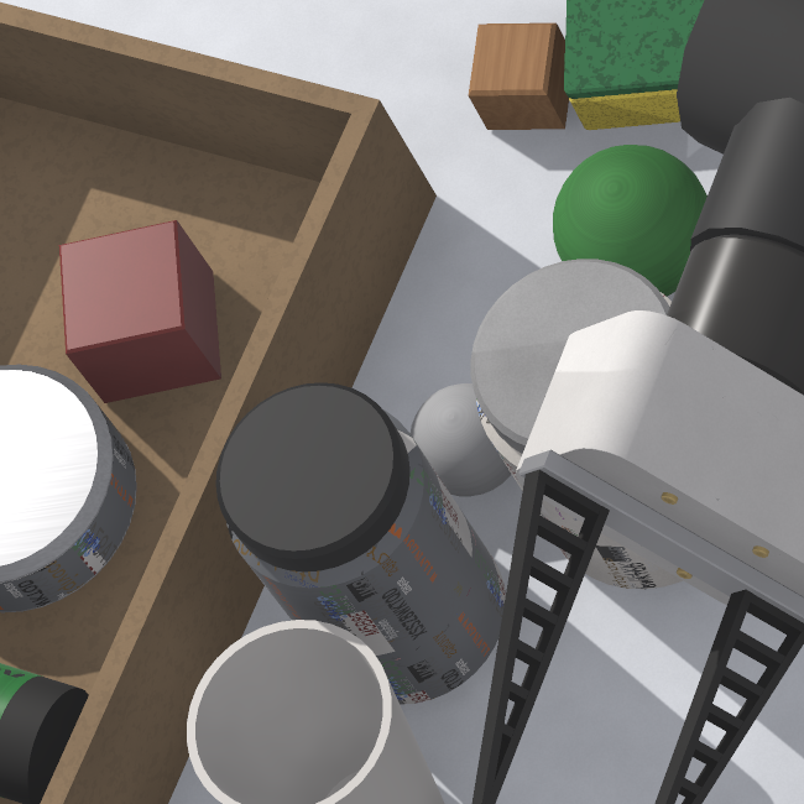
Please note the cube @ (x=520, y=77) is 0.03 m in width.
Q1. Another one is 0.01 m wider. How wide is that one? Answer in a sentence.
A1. That comes to 0.04 m.

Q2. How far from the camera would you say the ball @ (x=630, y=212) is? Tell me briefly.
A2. 1.58 m from the camera.

